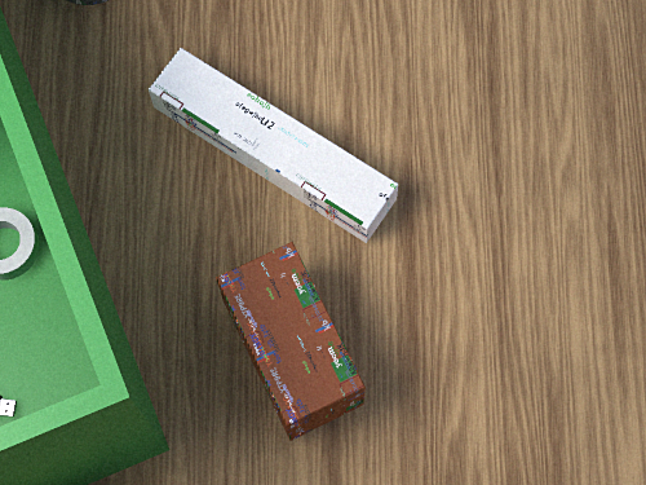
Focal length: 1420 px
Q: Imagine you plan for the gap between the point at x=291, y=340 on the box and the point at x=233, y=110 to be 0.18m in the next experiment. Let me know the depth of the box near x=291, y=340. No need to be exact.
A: 1.04m.
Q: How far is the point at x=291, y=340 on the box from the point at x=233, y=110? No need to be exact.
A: 0.2m.
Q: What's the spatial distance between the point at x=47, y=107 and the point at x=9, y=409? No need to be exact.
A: 0.25m.
